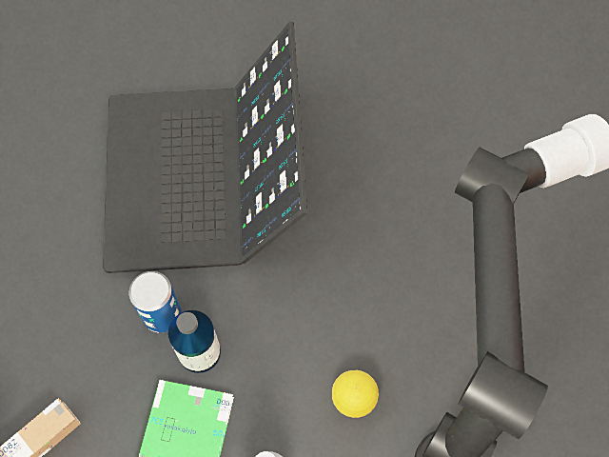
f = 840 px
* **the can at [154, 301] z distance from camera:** 1.29 m
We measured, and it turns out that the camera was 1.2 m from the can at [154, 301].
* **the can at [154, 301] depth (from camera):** 1.2 m
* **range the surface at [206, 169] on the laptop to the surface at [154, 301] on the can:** 0.29 m
